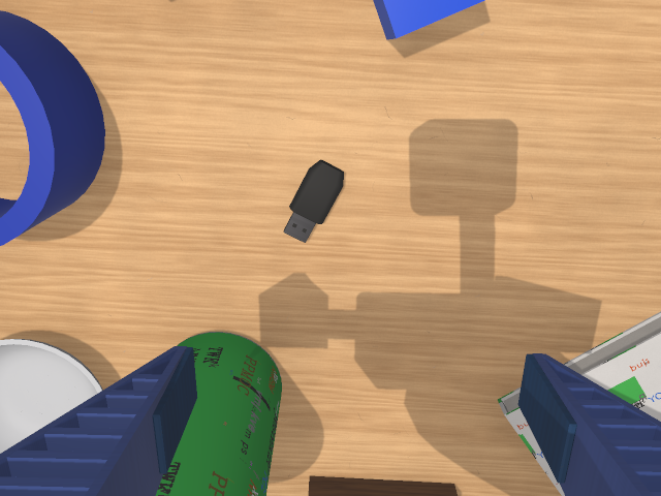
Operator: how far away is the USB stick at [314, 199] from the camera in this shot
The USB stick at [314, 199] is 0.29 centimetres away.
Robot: Roughly 25 centimetres. The 0.29 centimetres figure must have the wrong number or unit.
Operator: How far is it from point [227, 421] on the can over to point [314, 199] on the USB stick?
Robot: ~10 centimetres
